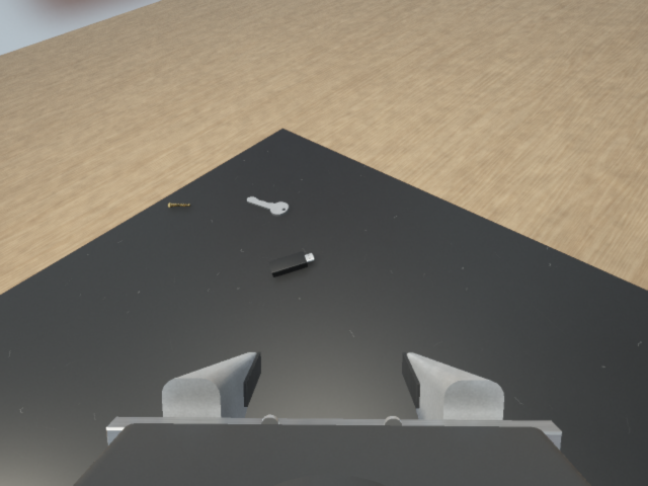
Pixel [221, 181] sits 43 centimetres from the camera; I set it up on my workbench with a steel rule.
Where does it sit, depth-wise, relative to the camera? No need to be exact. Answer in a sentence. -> It's 43 centimetres, as stated.
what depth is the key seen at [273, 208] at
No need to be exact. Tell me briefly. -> Depth: 38 centimetres.
